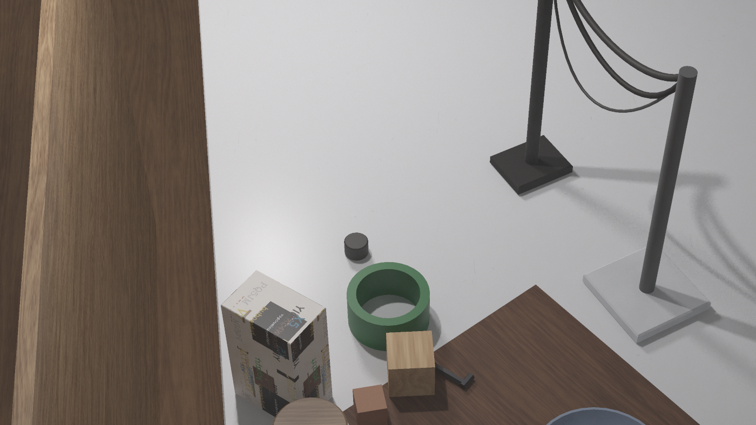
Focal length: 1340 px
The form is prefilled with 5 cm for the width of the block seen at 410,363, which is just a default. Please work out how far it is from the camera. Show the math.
Physical span ≈ 5.3 cm
Edges: (387, 364), (434, 362)
Span in pixels = sqrt((434 - 387)^2 + (364 - 362)^2) = 47 px
Depth = focal length * physical span / span in pixels = 1340 * 5.3 / 47 = 151.1 cm
